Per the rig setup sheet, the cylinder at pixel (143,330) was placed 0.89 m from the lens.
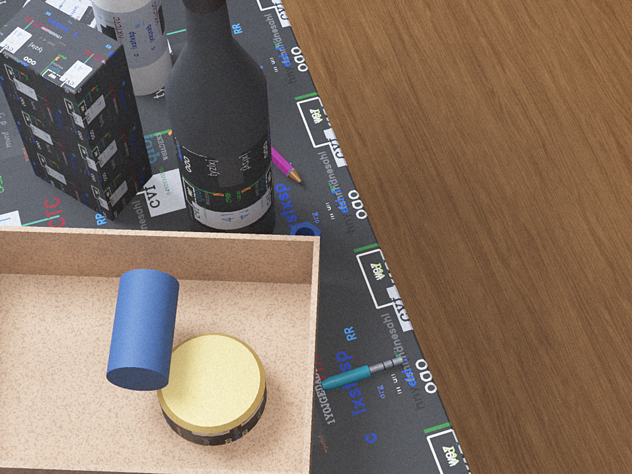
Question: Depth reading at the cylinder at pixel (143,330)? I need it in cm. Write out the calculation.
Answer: Distance ≈ 89.0 cm, as given
No estimate is needed, so the answer is 89.0 cm.
